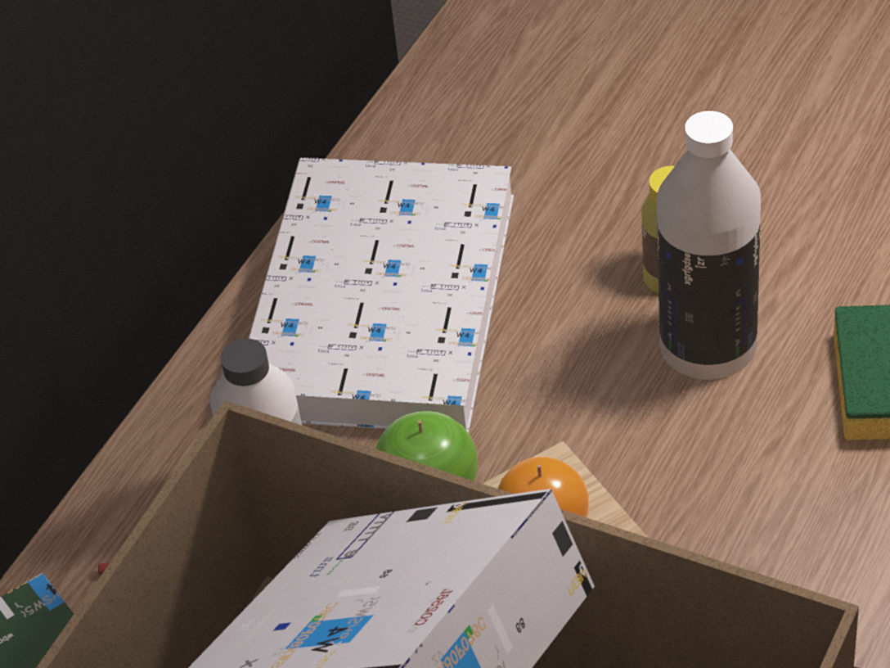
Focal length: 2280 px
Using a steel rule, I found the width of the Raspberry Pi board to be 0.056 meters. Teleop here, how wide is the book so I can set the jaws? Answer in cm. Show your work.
Depth: about 164.3 cm
Edges: (268, 268), (491, 311)
Size in the image = sqrt((491 - 268)^2 + (311 - 268)^2) = 227 px
True size = depth * size in the image / focal length = 164.3 * 227 / 2280 = 16.4 cm
